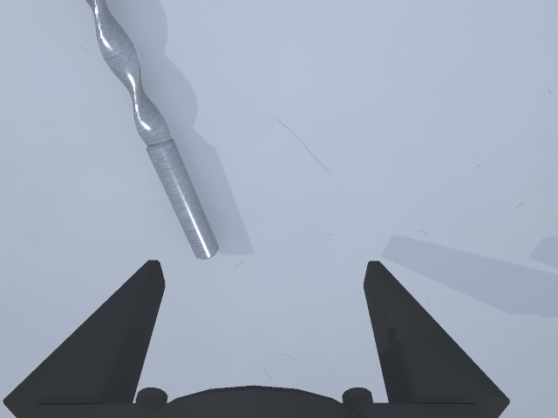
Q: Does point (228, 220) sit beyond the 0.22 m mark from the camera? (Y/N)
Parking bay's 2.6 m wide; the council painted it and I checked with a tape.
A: N.
